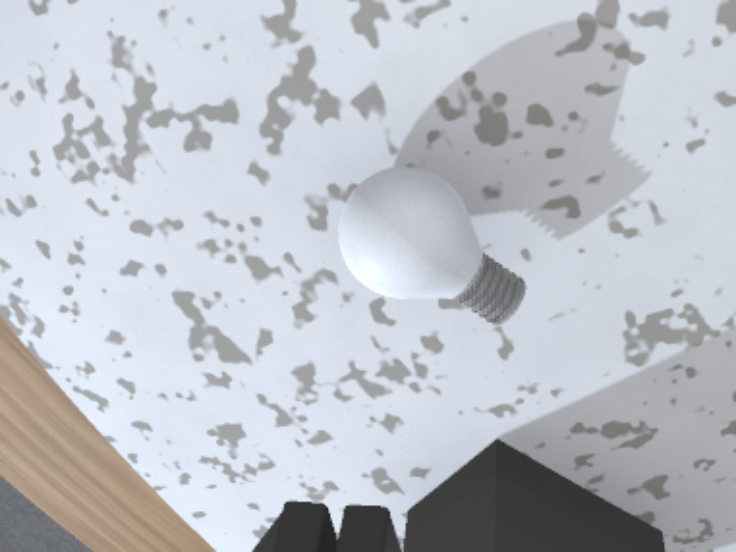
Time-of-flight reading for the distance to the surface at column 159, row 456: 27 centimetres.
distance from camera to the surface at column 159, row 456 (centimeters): 27
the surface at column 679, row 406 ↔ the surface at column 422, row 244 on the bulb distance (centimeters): 11
